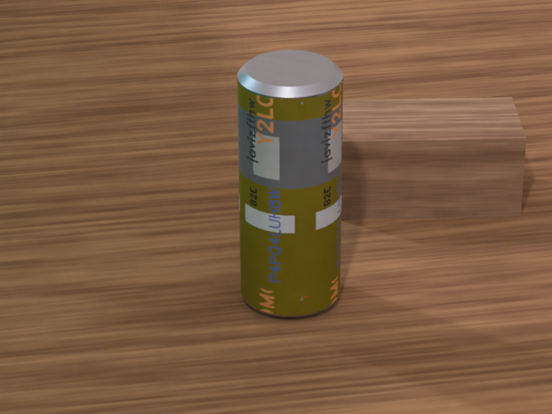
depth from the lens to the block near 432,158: 38.9 in
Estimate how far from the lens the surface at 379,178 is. 39.2 in
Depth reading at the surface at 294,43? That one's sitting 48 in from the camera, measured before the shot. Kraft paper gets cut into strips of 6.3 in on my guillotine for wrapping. 48 in
